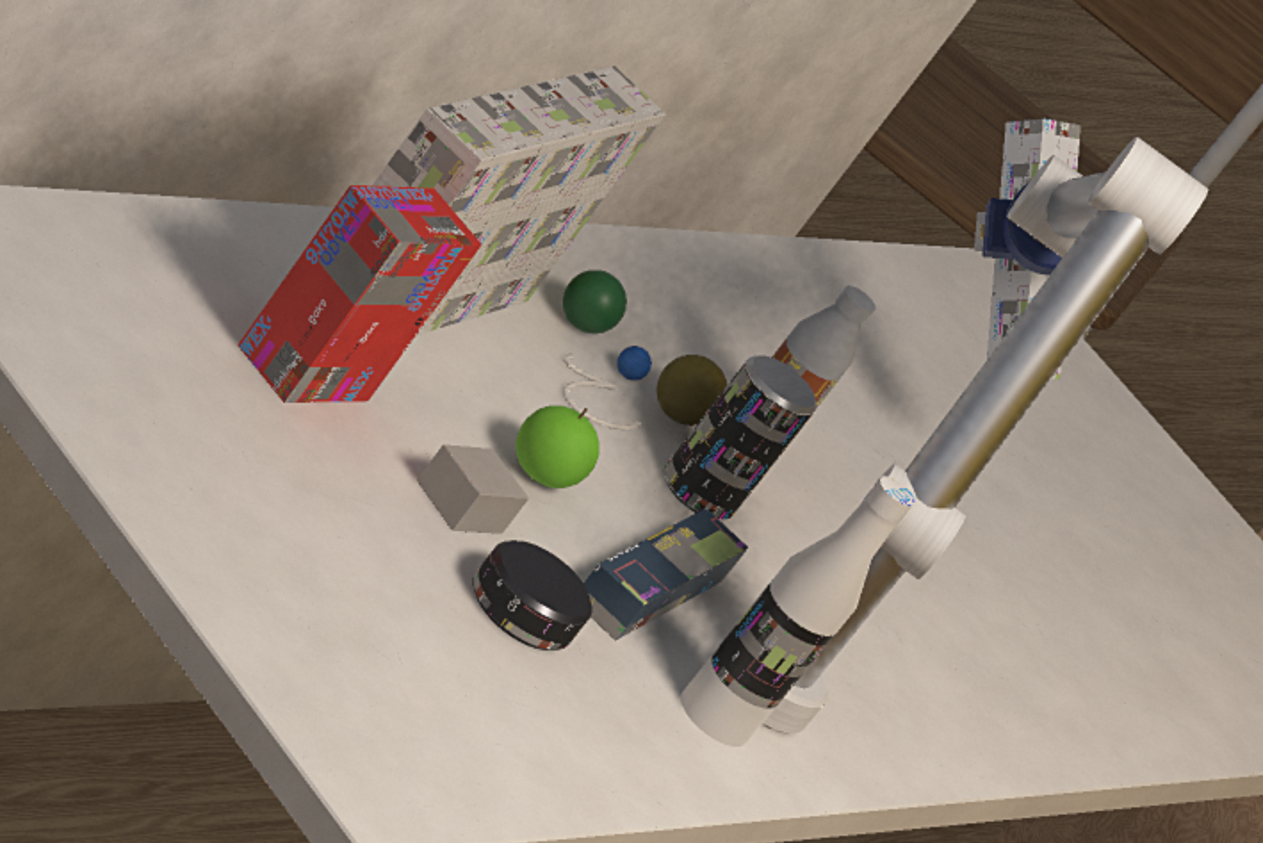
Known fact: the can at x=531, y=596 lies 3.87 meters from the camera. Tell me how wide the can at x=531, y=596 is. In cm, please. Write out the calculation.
Depth ≈ 387.0 cm (from the question)
Edge pixels: (487, 560), (578, 631)
Apparent size = √((578 - 487)² + (631 - 560)²) = 115 px
Focal length ≈ 4830 px
Actual size = depth · apparent size / focal length = 387.0 · 115 / 4830 = 9.2 cm
